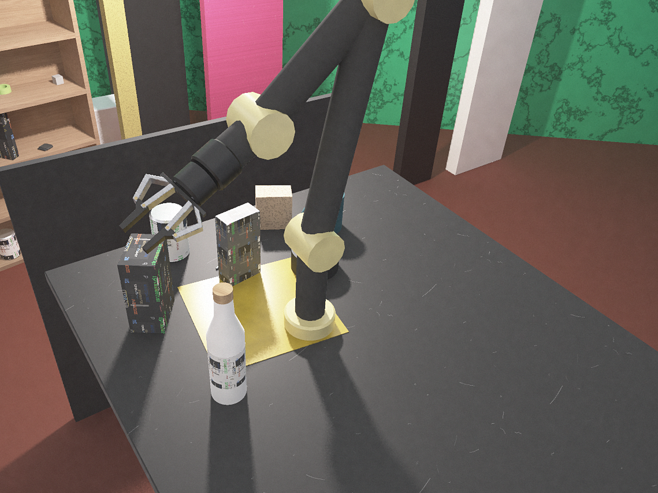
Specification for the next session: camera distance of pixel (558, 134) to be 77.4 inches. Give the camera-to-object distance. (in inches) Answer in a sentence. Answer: Pixel (558, 134) is at a depth of 144 inches.
